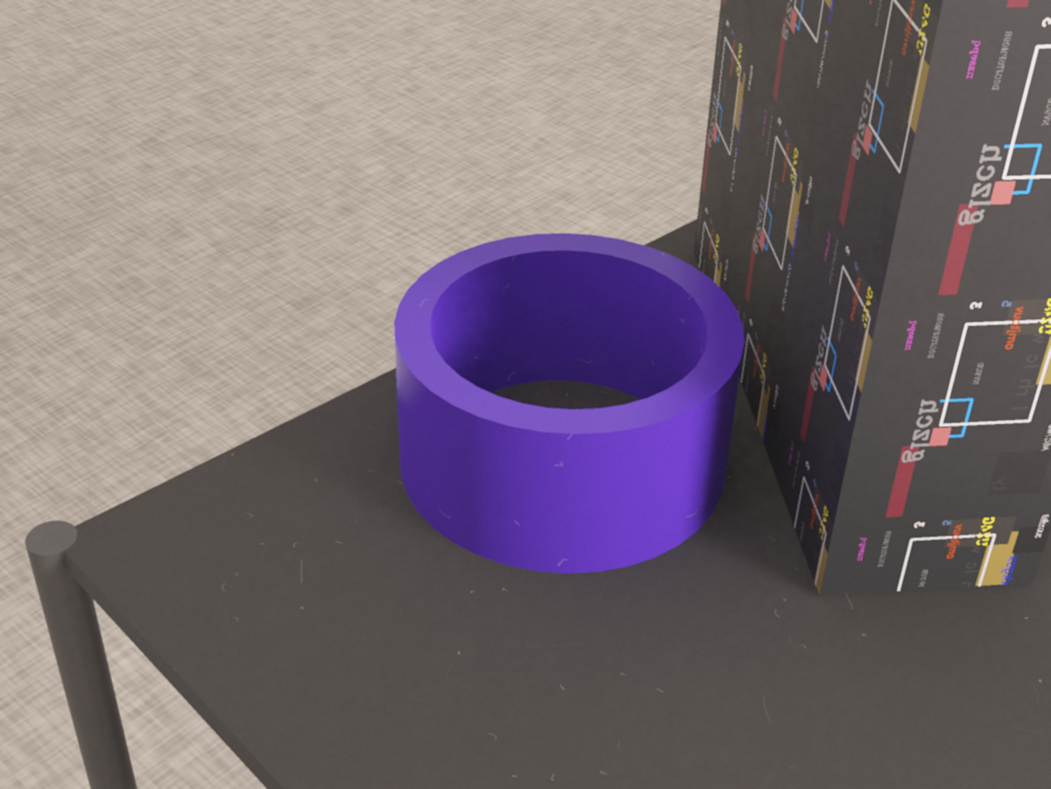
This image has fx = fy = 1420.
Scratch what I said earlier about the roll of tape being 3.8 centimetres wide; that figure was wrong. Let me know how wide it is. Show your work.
Depth ≈ 38.0 cm
Edges: (398, 403), (735, 403)
Span in the image = 735 − 398 = 337 px
True span = depth × span in the image ÷ focal length = 38.0 × 337 ÷ 1420 = 9.0 cm
